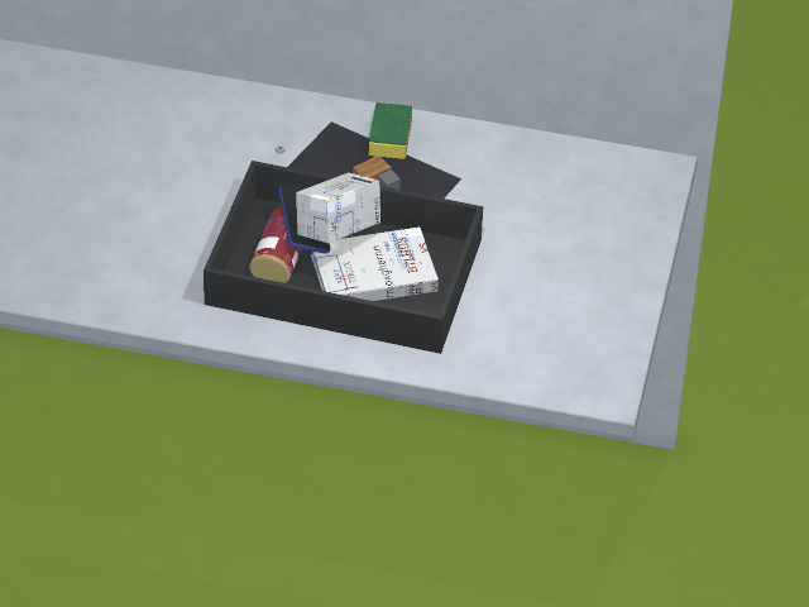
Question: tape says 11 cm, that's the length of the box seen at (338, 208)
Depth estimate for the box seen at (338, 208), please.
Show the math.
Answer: Real size = 11.0 cm (your figure)
Opposite edges: (297, 223), (378, 192)
Apparent size = sqrt((378 - 297)**2 + (223 - 192)**2) = 87 px
Focal length ~ 3140 px
Distance = focal length * real size / apparent size = 3140 * 11.0 / 87 = 397.0 cm
